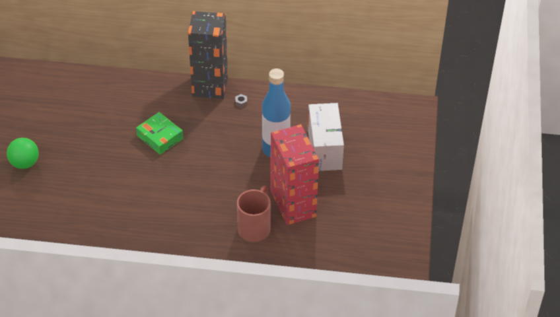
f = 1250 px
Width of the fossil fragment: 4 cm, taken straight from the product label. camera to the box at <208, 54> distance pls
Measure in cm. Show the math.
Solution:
Physical span ≈ 8.1 cm
Opposite edges: (189, 55), (226, 54)
Span in the image = √((226 - 189)² + (55 - 54)²) = 37 px
Depth = focal length × physical span / span in the image = 1250 × 8.1 / 37 = 273.6 cm
